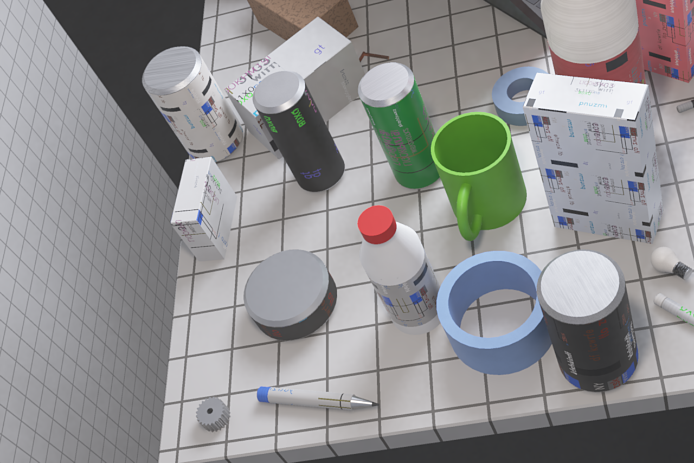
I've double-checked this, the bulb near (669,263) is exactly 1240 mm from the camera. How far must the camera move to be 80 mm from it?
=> 1160 mm
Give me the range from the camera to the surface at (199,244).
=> 1456 mm
